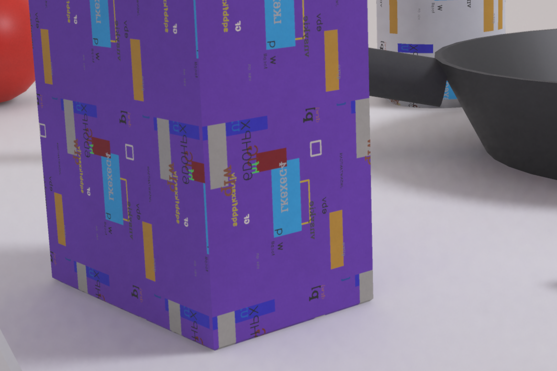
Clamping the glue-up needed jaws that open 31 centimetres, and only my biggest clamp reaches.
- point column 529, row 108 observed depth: 46.5 centimetres.
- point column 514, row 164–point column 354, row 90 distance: 19.8 centimetres.
